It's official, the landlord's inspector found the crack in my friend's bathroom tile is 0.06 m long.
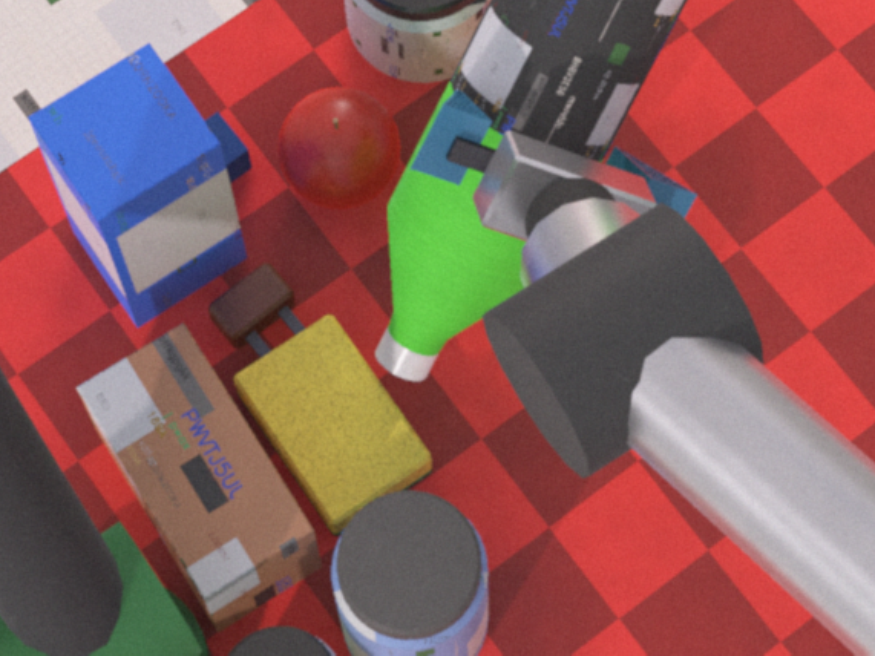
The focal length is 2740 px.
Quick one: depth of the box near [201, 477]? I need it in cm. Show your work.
Actual size ≈ 6.4 cm
Edge pixels: (146, 510), (257, 443)
Apparent size = sqrt((257 - 146)^2 + (510 - 443)^2) = 130 px
Distance from the camera = focal length * actual size / apparent size = 2740 * 6.4 / 130 = 134.9 cm
